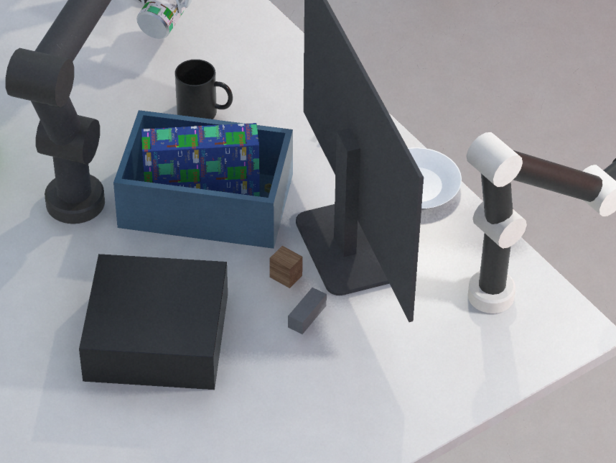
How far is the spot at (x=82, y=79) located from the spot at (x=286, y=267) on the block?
It's about 2.3 feet.
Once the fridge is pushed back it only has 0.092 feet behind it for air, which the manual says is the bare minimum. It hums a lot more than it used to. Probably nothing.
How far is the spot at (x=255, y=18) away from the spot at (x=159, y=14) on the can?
It comes to 0.9 feet.
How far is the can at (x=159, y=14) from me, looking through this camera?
Close to 12.6 feet.
